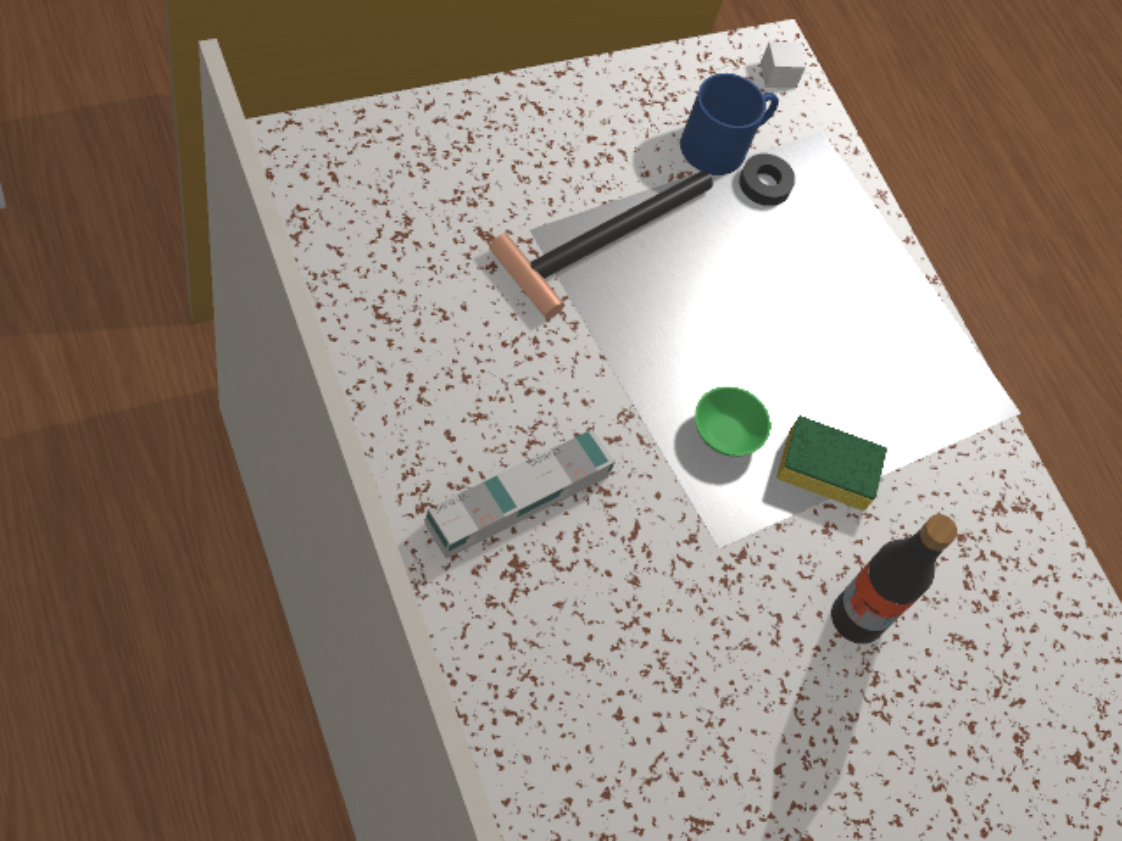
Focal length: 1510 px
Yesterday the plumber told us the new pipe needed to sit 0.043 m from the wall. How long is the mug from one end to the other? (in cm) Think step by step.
Depth ≈ 184.0 cm
Edge pixels: (699, 170), (748, 79)
Apparent span = sqrt((748 - 699)^2 + (170 - 79)^2) = 103 px
Real span = depth * apparent span / focal length = 184.0 * 103 / 1510 = 12.6 cm
